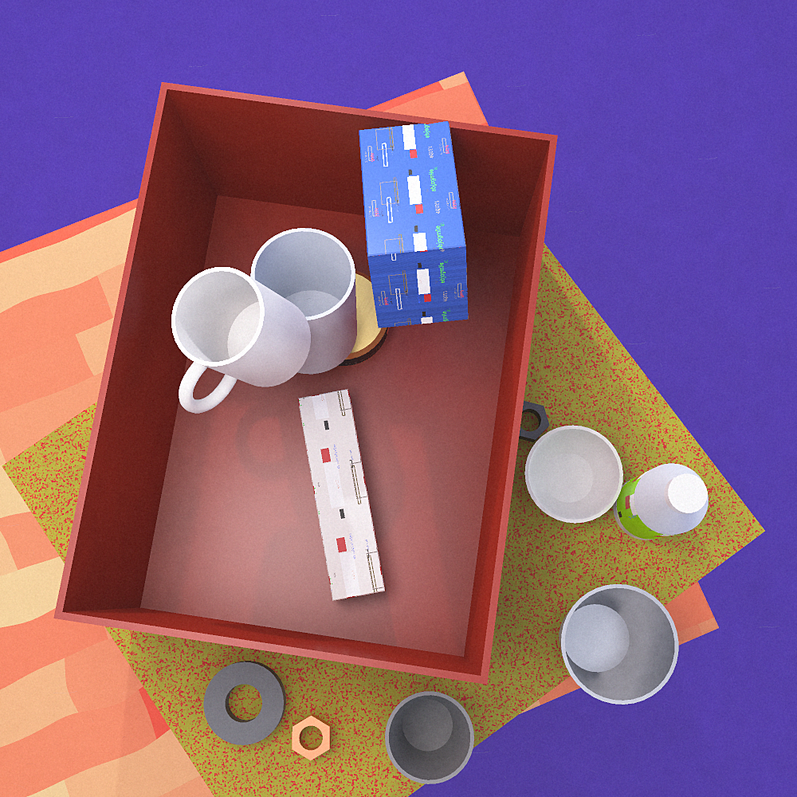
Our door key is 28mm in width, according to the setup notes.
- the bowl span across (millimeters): 85
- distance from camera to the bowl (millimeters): 960
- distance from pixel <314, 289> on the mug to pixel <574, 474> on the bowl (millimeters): 288
